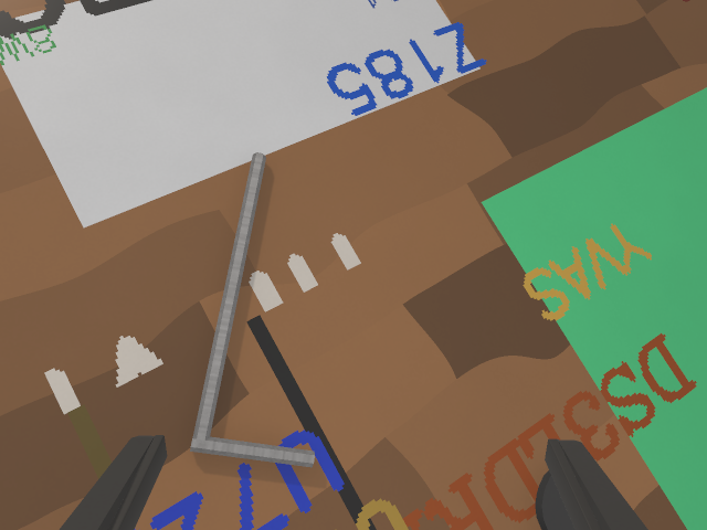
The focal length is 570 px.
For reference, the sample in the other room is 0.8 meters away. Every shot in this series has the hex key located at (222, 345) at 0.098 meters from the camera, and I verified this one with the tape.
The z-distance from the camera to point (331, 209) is 0.113 meters.
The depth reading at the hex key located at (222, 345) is 0.098 meters.
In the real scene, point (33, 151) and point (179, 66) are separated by 0.032 meters, point to point.
